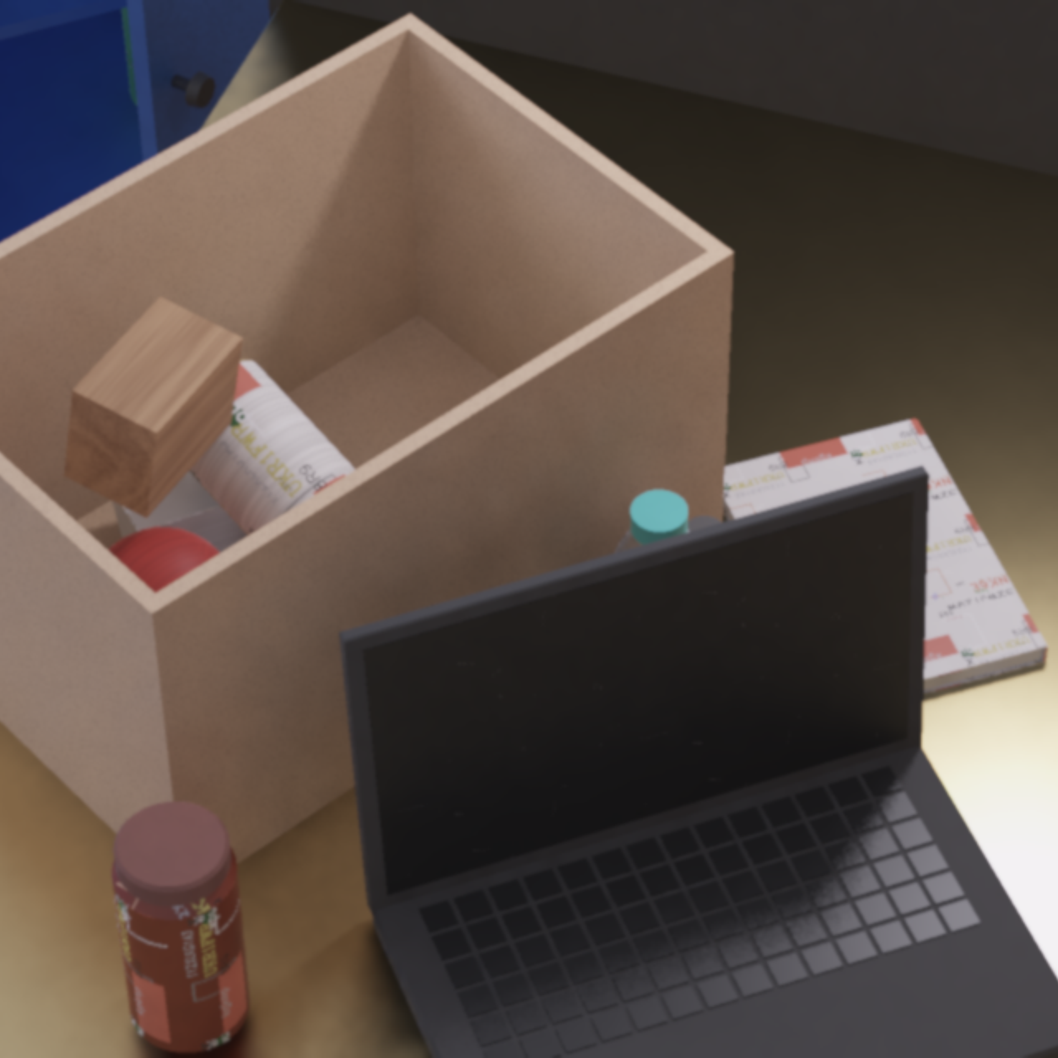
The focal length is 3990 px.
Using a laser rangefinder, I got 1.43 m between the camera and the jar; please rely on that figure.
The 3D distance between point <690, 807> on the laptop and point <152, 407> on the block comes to 0.26 m.
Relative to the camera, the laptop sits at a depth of 1.55 m.
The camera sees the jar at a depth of 1.43 m.
